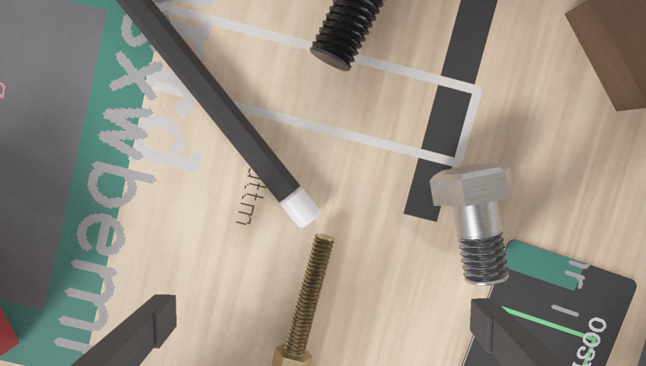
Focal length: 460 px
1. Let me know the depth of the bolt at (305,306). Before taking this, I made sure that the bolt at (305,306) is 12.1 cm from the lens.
12.1 cm.
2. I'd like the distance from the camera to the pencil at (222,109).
~11.7 cm.
